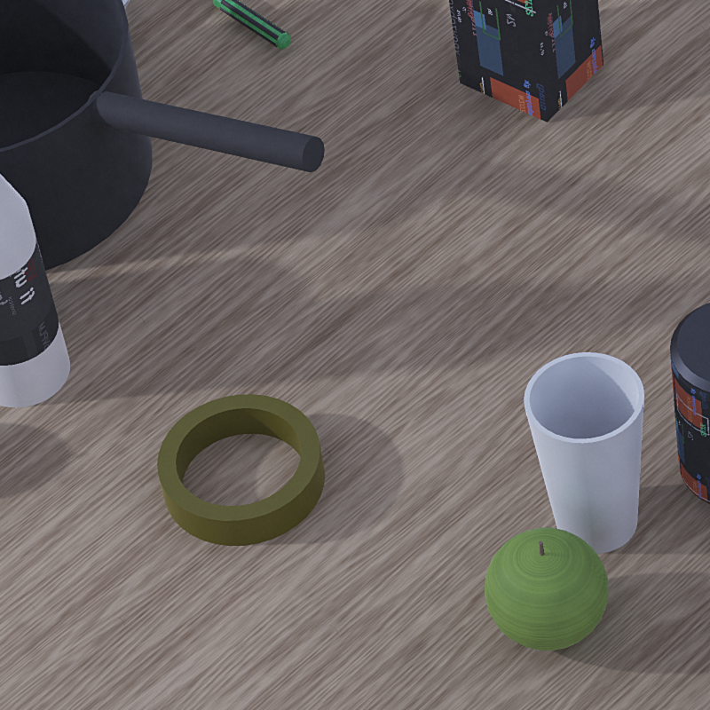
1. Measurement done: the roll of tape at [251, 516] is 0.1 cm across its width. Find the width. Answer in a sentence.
Roughly 0.1 meters. The 0.1 cm figure must have the wrong number or unit.
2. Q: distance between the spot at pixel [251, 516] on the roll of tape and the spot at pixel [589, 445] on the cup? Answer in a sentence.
It's about 0.22 meters.
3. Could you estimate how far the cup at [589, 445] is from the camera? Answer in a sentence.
The camera is 1.87 meters from the cup at [589, 445].
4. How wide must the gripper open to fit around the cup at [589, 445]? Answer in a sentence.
I'd say 0.06 meters.
